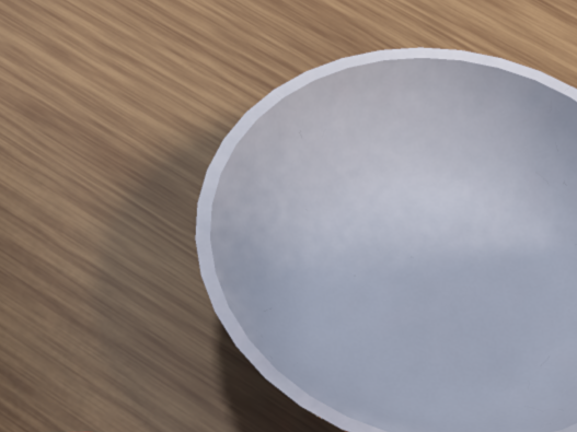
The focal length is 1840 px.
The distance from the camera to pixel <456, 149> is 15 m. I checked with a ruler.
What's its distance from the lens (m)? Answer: It looks closer to 0.417 m, so I'd double-check that 15 m.
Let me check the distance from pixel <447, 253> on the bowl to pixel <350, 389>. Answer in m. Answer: ~0.044 m
